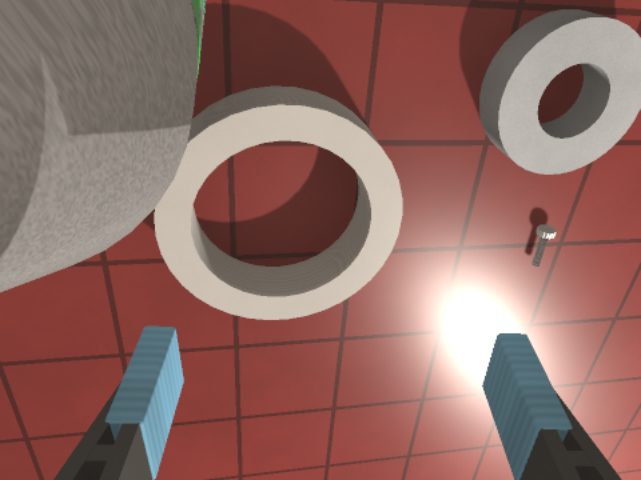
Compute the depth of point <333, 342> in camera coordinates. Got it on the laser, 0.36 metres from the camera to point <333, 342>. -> 0.36 metres.
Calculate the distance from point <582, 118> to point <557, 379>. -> 0.24 metres.
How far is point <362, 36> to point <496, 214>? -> 0.142 metres.
